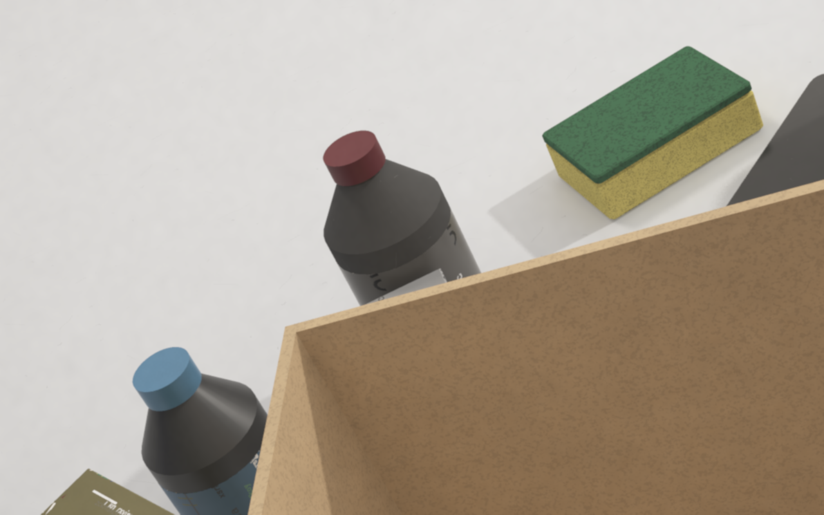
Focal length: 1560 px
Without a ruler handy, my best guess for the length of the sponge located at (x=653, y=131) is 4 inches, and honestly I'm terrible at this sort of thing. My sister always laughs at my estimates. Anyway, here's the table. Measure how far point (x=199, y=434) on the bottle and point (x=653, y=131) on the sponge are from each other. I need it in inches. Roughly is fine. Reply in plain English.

The straight-line distance between point (x=199, y=434) on the bottle and point (x=653, y=131) on the sponge is 13 inches.

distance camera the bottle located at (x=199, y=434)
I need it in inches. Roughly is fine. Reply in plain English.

The scene depth at the bottle located at (x=199, y=434) is 29 inches.

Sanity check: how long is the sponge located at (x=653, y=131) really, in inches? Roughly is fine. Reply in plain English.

The overall length of the sponge located at (x=653, y=131) works out to 5 inches.

